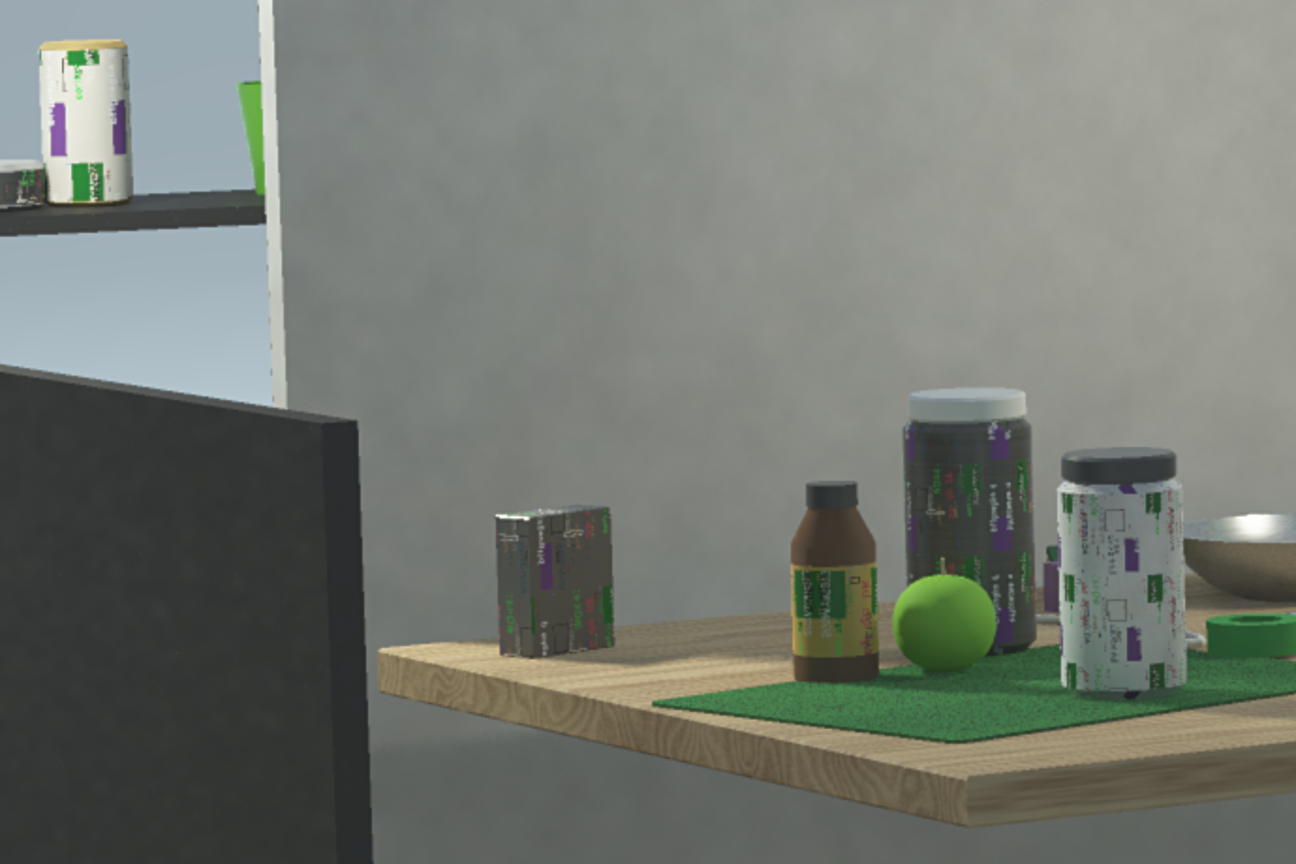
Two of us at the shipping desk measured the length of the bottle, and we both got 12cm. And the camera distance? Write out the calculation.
Physical size: about 12.0 cm, as given
Opposite edges: (831, 481), (837, 682)
Apparent size = sqrt((837 - 831)^2 + (682 - 481)^2) = 201 px
Focal length: about 7480 px
Distance from the camera = focal length * physical size / apparent size = 7480 * 12.0 / 201 = 446.6 cm
